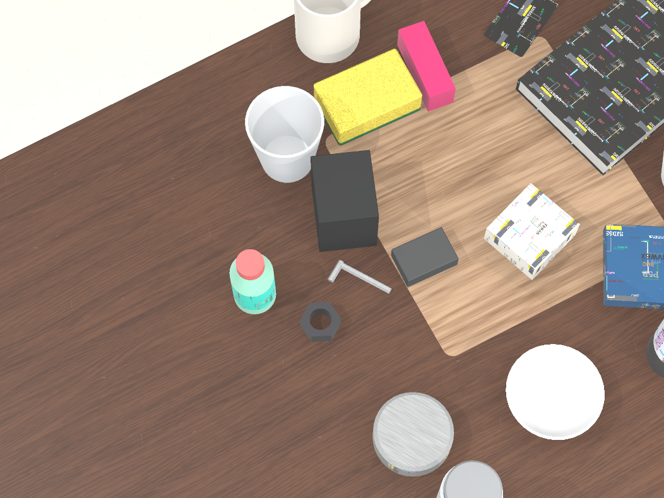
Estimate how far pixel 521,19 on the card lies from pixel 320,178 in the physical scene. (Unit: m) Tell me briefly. approx 0.35 m
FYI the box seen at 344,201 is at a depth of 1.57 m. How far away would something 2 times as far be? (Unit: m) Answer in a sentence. Going by the figure you gave, it's 3.14 m.
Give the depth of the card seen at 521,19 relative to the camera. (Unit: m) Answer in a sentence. The camera is 1.75 m from the card seen at 521,19.
